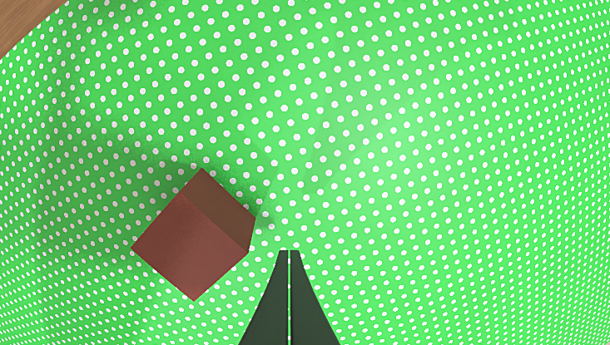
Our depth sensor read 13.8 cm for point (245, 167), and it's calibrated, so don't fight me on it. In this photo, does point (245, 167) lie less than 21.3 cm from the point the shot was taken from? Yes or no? Yes.
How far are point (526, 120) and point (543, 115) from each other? 1.2 cm
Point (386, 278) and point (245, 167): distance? It comes to 8.6 cm.
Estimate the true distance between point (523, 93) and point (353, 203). I get 9.7 cm.
